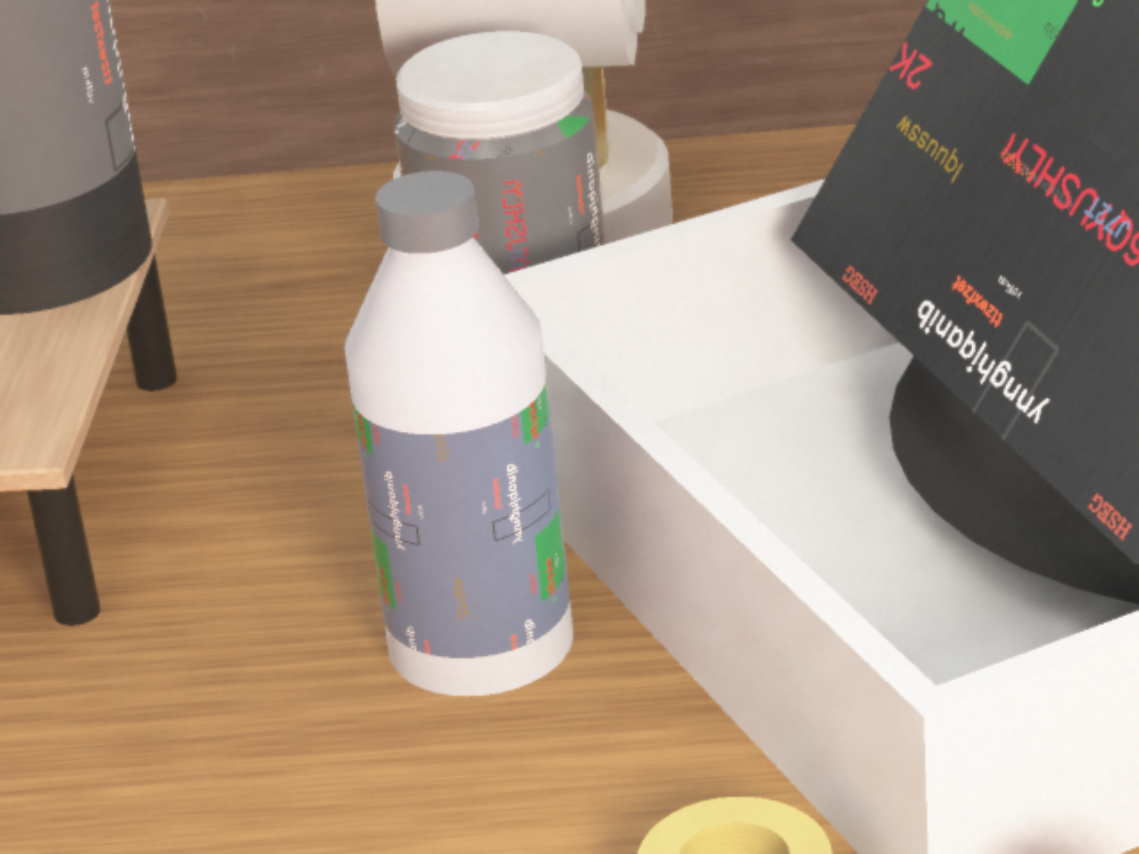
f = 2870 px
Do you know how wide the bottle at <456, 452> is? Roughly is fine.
approx. 6 cm
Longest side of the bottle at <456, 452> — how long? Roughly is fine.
approx. 17 cm
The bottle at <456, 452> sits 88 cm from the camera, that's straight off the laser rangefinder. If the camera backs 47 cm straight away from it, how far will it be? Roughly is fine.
135 cm
